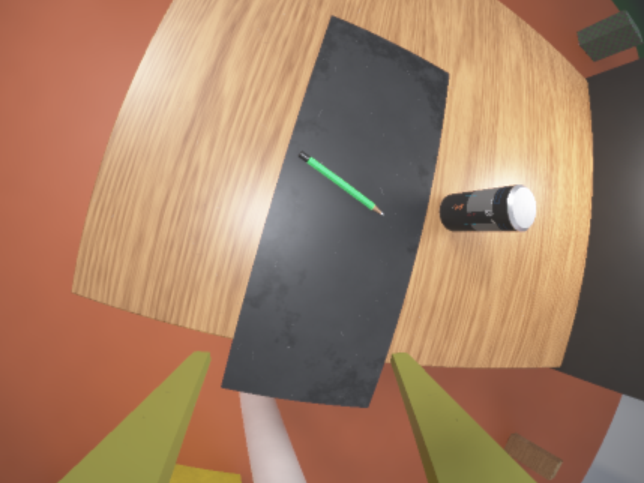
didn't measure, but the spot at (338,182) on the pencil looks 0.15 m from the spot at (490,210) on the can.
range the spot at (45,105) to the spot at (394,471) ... 2.41 m
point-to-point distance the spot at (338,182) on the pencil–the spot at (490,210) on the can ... 0.18 m
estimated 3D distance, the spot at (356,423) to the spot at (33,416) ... 1.51 m
